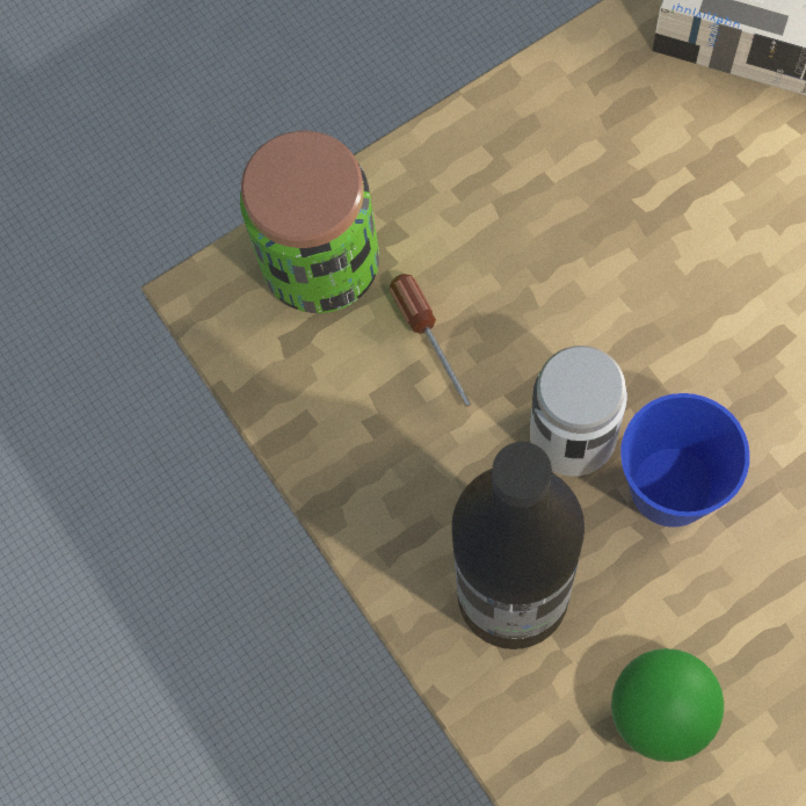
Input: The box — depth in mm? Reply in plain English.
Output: The box sits about 1143 mm away.
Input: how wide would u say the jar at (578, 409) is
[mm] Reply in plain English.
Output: Close to 58 mm.
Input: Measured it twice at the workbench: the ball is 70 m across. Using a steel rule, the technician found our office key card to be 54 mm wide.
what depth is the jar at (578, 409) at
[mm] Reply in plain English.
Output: Its depth is about 1009 mm.
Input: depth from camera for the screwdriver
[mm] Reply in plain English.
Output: 1122 mm or so.
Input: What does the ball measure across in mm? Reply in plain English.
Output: Roughly 70 mm. The 70 m figure must have the wrong number or unit.
